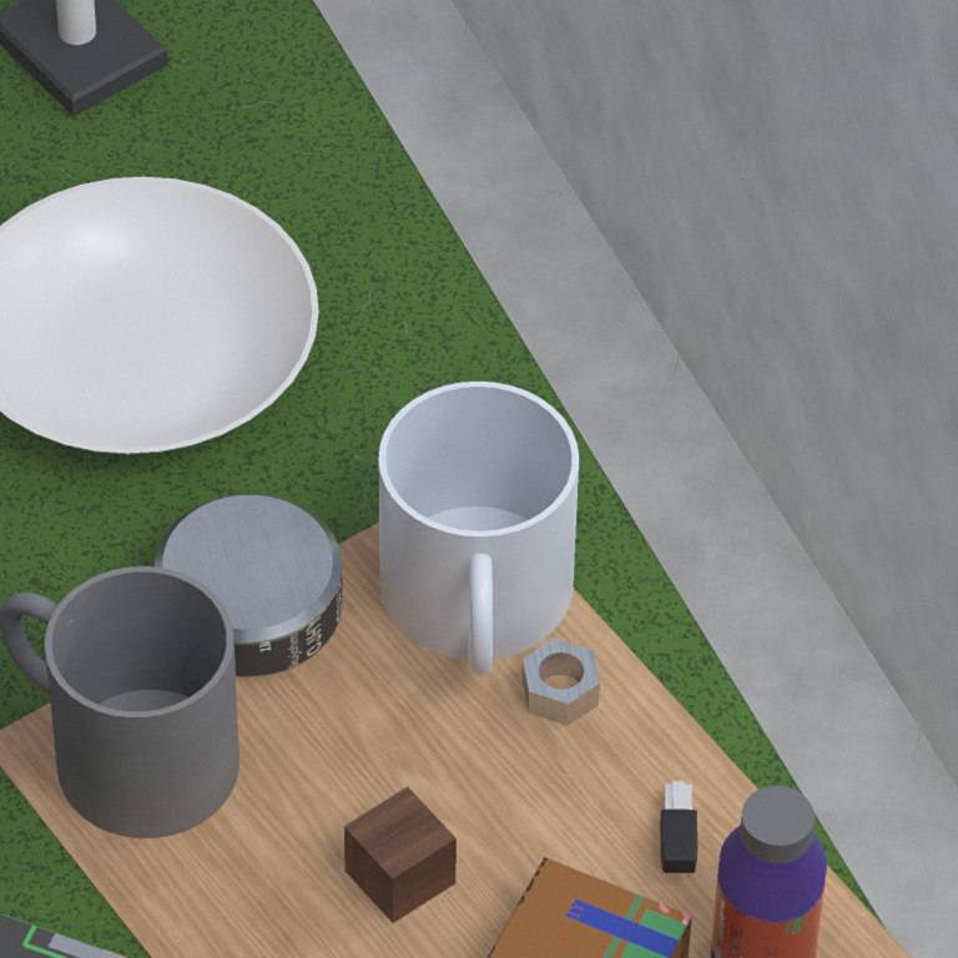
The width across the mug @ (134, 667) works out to 0.08 meters.
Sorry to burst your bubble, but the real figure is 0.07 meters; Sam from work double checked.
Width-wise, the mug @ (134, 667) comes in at 0.07 meters.
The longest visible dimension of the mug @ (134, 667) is 0.1 meters.
